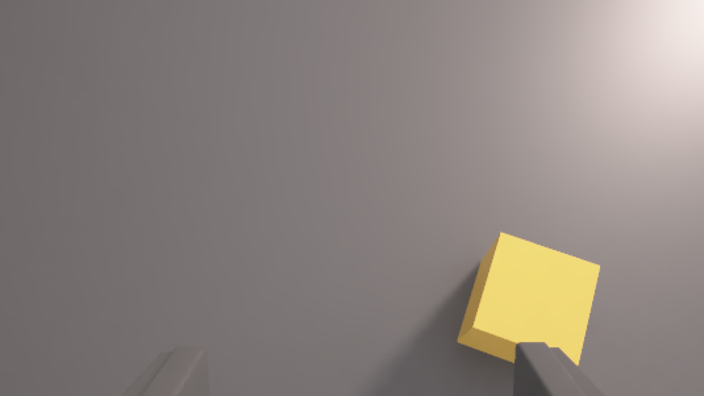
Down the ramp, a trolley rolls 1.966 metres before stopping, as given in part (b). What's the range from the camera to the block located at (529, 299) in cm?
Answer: 21.9 cm
